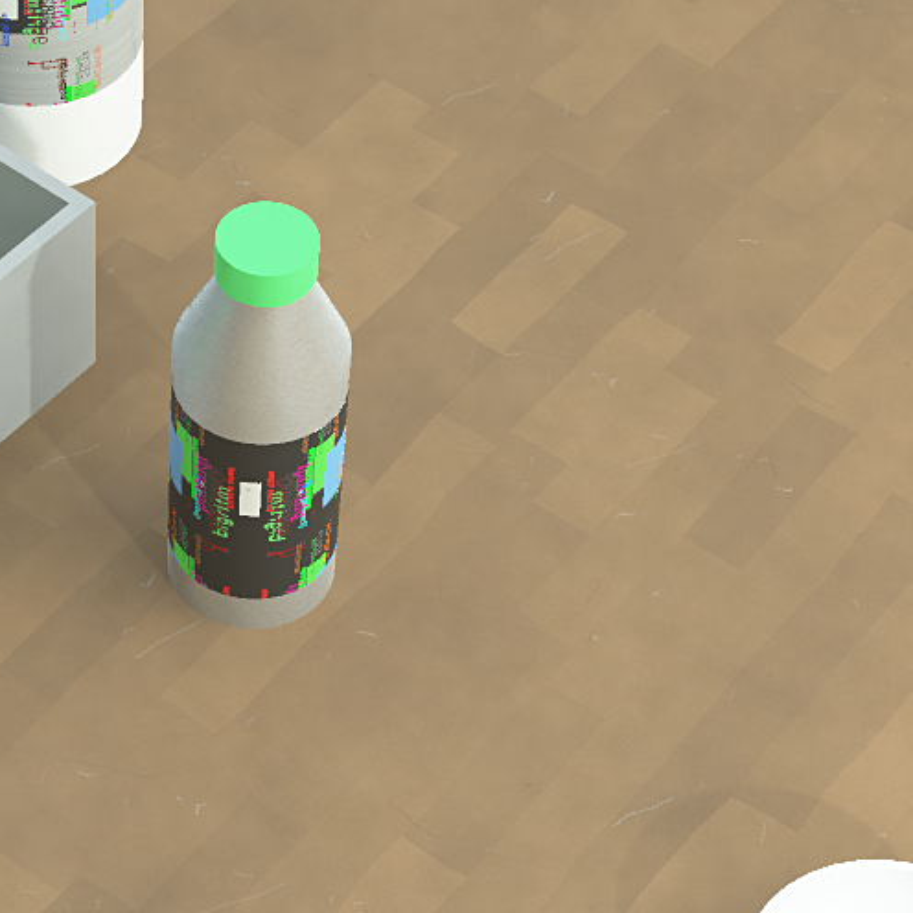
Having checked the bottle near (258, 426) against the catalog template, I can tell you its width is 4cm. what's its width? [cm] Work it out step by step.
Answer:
True size = 4.0 cm (from the question)
There's nothing to calculate: the width is 4.0 cm.
